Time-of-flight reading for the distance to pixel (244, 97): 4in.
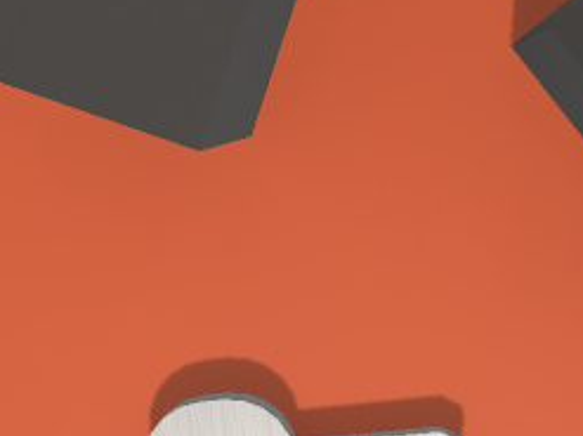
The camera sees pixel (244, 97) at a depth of 4in.
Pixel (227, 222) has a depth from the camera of 5in.
